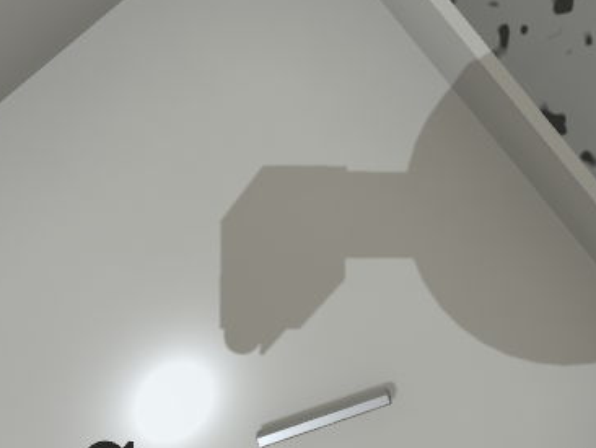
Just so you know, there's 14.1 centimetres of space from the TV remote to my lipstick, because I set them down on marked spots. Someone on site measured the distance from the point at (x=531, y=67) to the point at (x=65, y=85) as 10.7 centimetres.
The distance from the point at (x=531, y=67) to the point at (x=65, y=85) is 10.7 centimetres.
